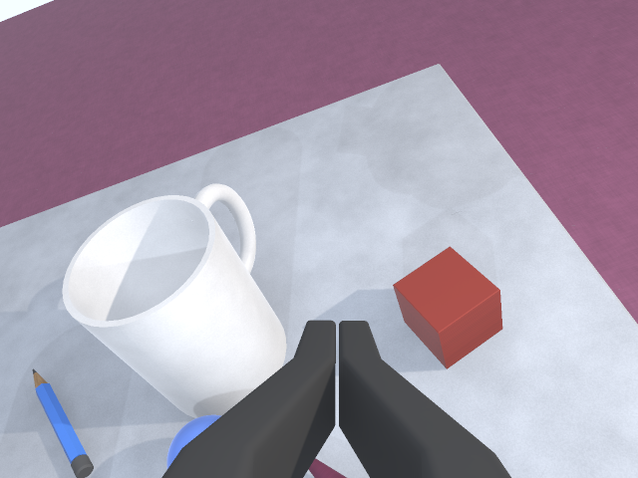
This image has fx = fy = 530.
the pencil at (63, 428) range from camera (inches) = 11.9
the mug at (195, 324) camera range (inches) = 9.2
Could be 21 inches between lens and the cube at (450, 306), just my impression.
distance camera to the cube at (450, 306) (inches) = 9.9
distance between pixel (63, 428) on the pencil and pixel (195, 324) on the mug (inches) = 5.3
